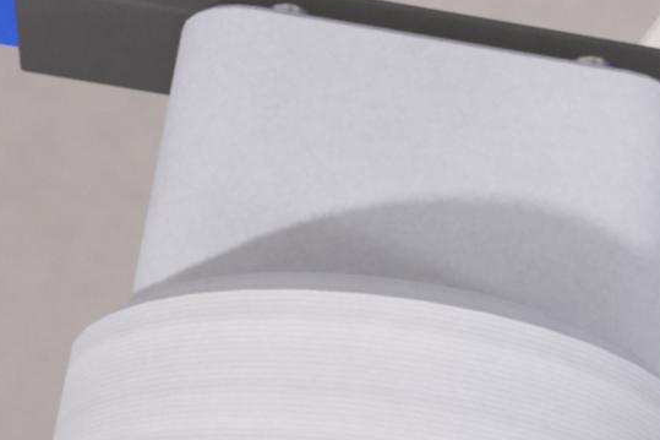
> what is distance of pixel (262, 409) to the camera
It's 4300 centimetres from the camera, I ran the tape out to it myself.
4300 centimetres can't be right. It looks like about 19.1 centimetres.
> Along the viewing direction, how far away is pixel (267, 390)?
19.2 centimetres
